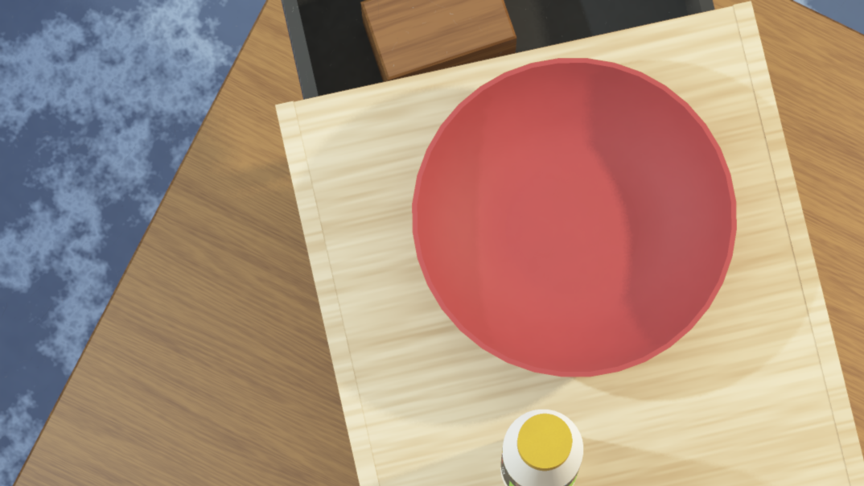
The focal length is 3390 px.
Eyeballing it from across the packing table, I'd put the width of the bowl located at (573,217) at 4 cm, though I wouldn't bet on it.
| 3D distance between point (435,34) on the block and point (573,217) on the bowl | 15 cm. |
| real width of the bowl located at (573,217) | 19 cm. |
